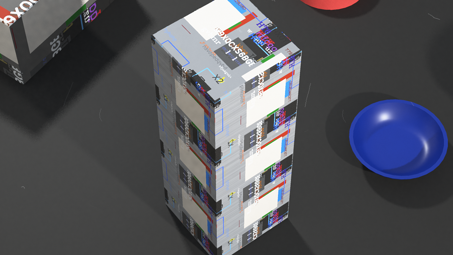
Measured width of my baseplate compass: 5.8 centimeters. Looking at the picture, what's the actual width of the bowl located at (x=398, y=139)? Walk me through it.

Depth: about 83.9 cm
Edges: (350, 127), (446, 151)
Size in the image = sqrt((446 - 350)^2 + (151 - 127)^2) = 99 px
Focal length: about 1080 px
Real size = depth * size in the image / focal length = 83.9 * 99 / 1080 = 7.7 cm
